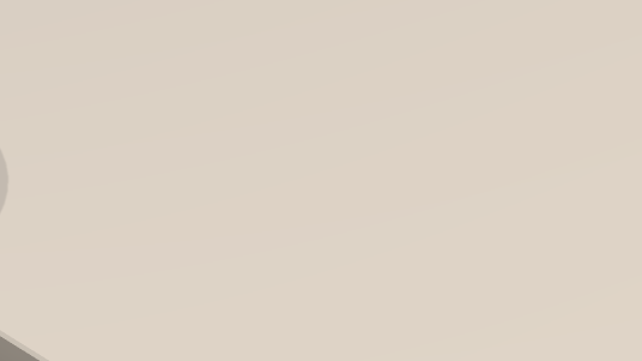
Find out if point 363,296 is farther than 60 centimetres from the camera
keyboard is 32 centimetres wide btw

nope

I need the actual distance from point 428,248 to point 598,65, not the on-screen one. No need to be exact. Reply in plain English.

A string stretched from point 428,248 to point 598,65 would measure 6 centimetres.

